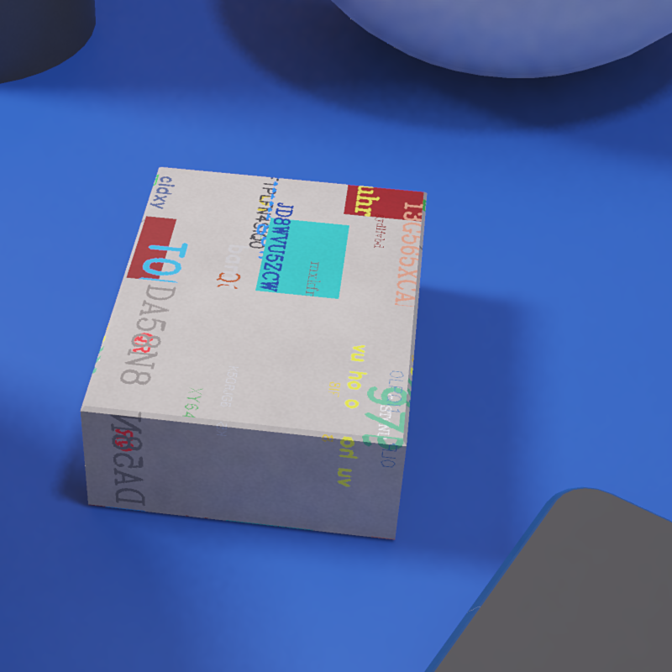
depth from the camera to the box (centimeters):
30.2
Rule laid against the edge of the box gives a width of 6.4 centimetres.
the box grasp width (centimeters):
6.4
